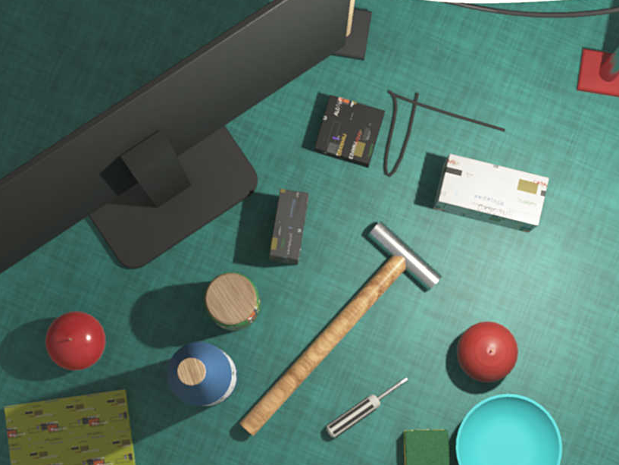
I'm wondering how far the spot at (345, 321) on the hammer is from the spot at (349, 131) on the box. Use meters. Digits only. 0.25
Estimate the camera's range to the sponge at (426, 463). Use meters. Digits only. 1.76
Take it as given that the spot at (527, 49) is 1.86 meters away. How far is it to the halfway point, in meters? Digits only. 0.93
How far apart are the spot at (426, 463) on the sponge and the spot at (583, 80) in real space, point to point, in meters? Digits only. 0.56
